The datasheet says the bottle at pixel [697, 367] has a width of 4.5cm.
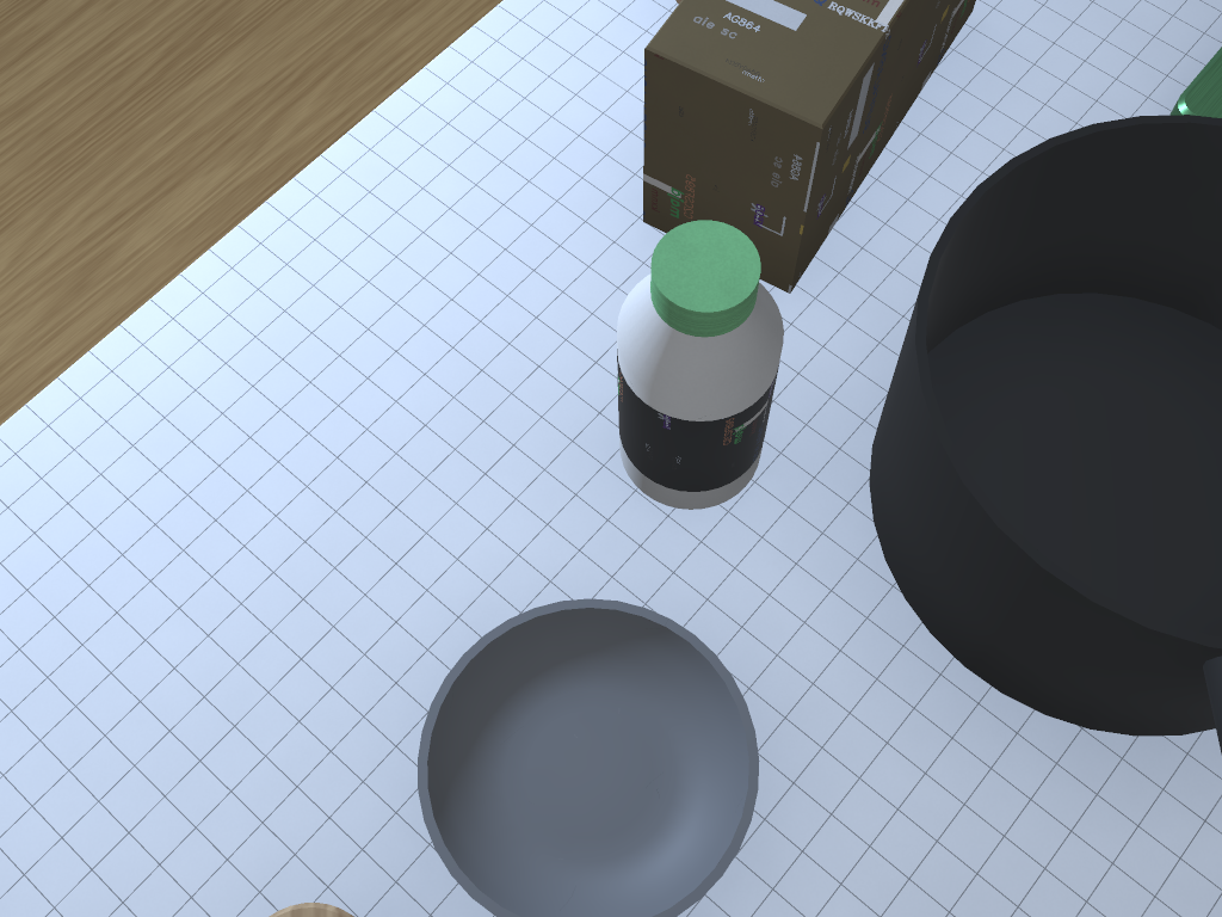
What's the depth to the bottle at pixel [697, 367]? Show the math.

Actual span ≈ 4.5 cm (as stated)
Endpoints: (617, 364), (778, 364)
Apparent span = 778 - 617 = 161 px
Focal length ≈ 1310 px
Distance = focal length · actual span / apparent span = 1310 · 4.5 / 161 = 36.6 cm
